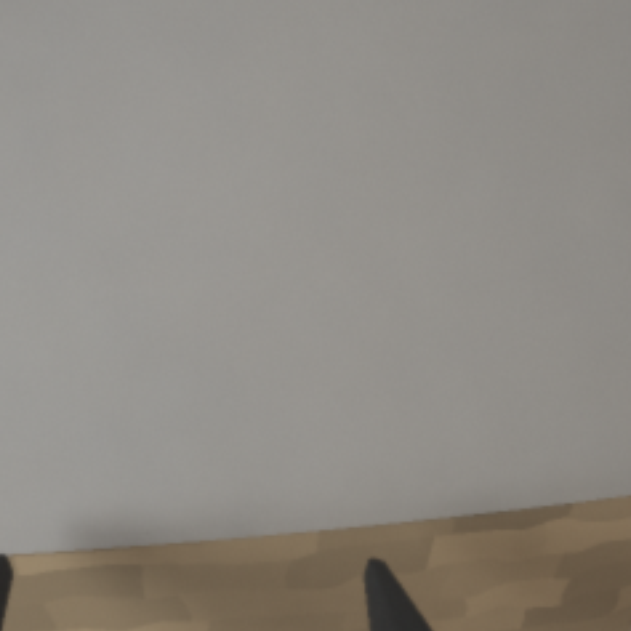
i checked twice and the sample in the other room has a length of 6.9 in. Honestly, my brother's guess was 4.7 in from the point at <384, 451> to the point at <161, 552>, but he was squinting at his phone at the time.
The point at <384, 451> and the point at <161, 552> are 2 in apart.
